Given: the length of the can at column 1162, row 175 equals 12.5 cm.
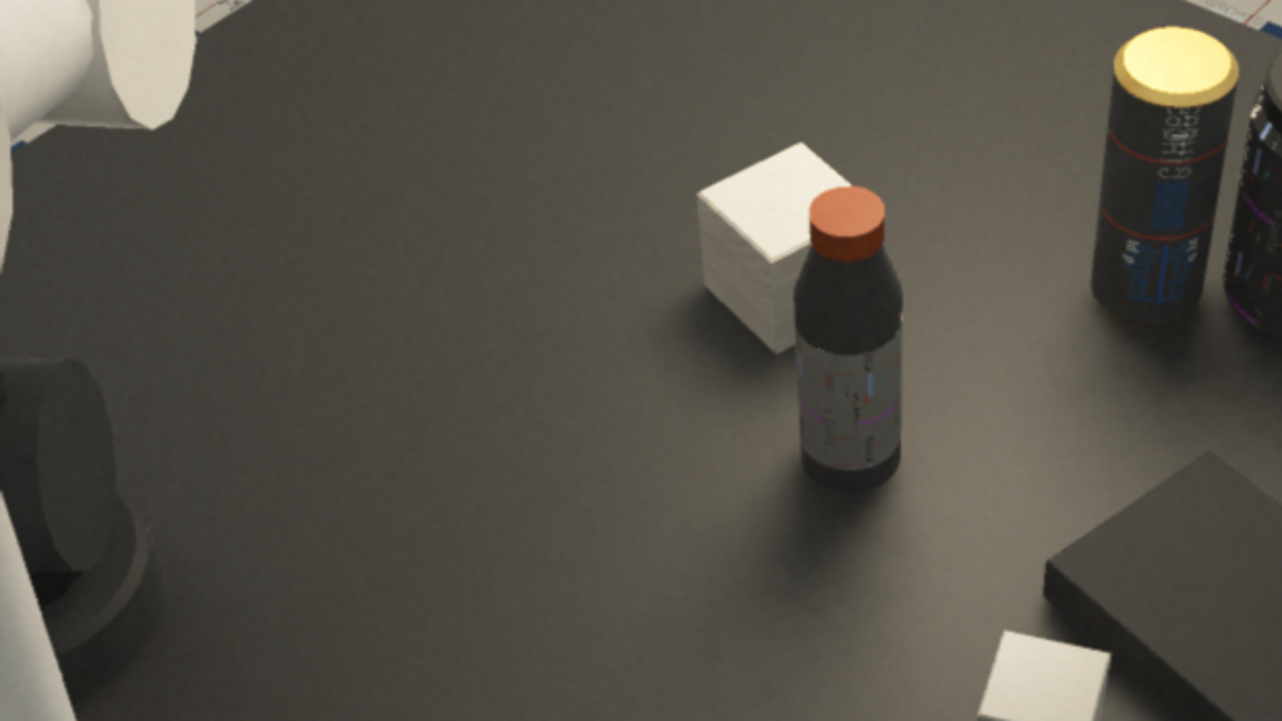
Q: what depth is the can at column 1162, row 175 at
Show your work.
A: Physical size = 12.5 cm (from the question)
Endpoints: (1134, 321), (1182, 31)
Apparent size = sqrt((1182 - 1134)**2 + (321 - 31)**2) = 294 px
Focal length ~ 2020 px
Depth = focal length * physical size / apparent size = 2020 * 12.5 / 294 = 85.9 cm
